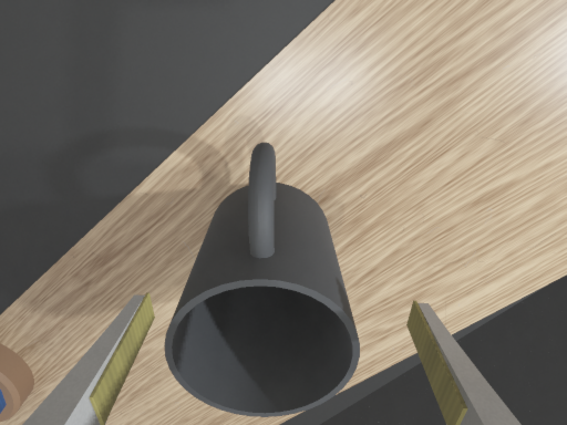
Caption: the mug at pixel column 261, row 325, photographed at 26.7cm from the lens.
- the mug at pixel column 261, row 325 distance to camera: 26.7cm.
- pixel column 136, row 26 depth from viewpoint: 22.3cm.
